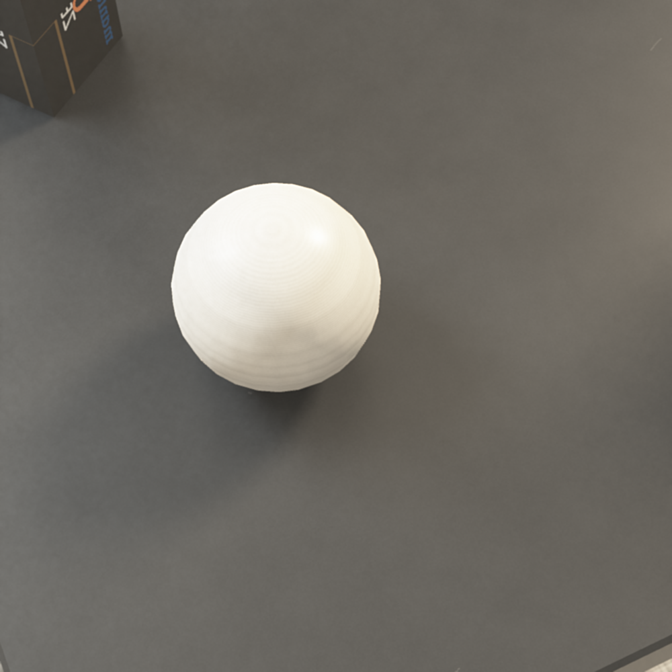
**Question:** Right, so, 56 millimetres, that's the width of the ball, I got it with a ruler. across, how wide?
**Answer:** 56 millimetres

